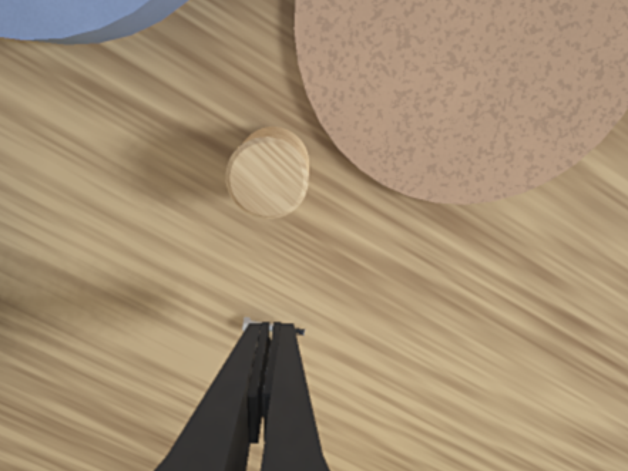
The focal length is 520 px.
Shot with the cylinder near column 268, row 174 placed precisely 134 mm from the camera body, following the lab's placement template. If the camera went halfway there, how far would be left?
67 mm
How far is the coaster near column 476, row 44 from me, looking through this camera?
148 mm
